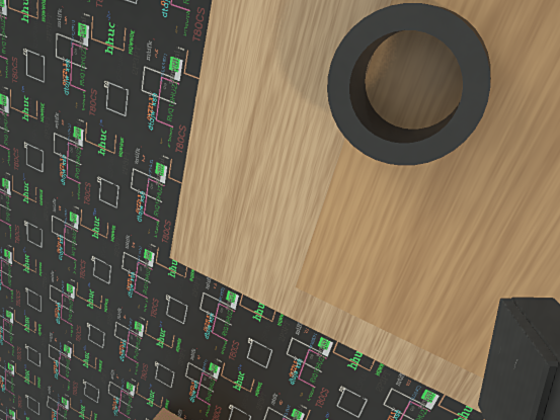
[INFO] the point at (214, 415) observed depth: 1844 mm.
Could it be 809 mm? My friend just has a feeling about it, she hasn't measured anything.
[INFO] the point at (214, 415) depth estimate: 1844 mm.
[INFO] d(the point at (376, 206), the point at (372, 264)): 57 mm.
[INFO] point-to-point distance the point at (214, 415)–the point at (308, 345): 590 mm.
